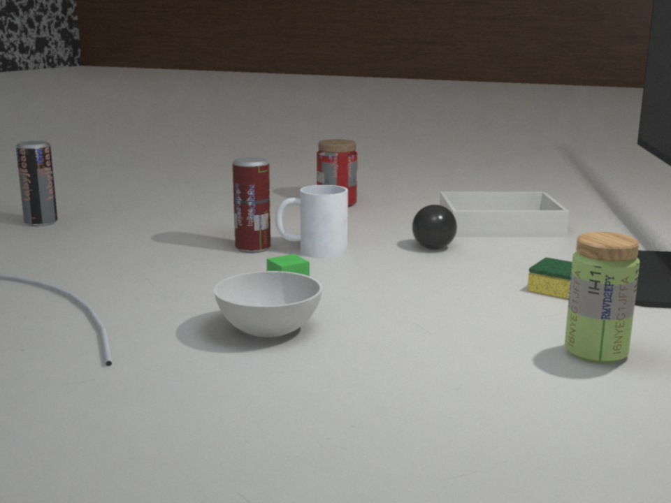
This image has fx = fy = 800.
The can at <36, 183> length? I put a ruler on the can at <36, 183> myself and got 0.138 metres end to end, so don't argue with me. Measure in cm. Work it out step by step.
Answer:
Real size ≈ 13.8 cm, as given
Answer: 13.8 cm
